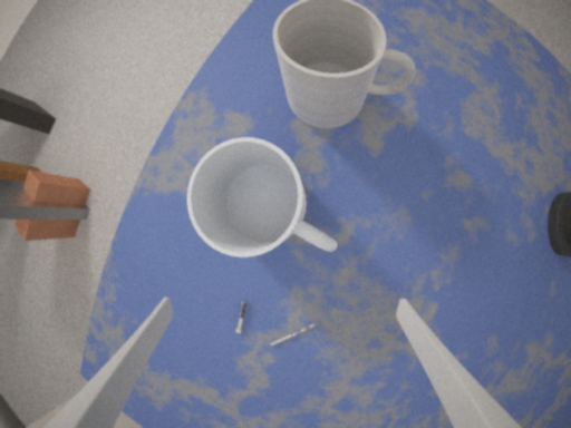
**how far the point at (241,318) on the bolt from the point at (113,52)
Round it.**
190 centimeters.

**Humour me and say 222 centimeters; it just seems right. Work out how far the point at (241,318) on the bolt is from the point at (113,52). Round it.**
190 centimeters.

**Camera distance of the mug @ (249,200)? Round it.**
27 centimeters.

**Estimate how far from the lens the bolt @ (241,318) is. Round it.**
26 centimeters.

